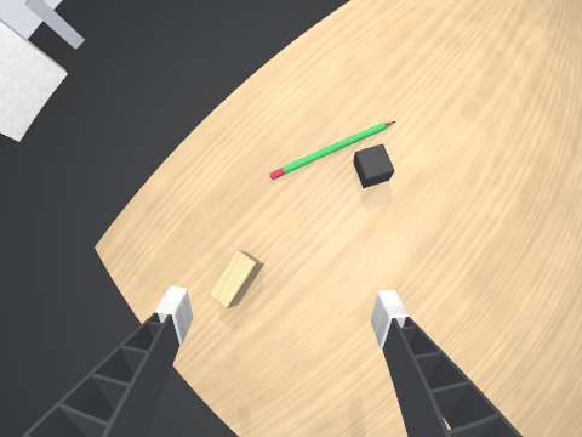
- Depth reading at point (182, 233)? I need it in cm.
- roughly 28.6 cm
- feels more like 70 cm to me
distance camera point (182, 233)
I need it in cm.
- roughly 28.6 cm
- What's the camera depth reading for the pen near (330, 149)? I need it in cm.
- roughly 27.2 cm
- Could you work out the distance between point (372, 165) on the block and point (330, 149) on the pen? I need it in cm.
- roughly 5.1 cm
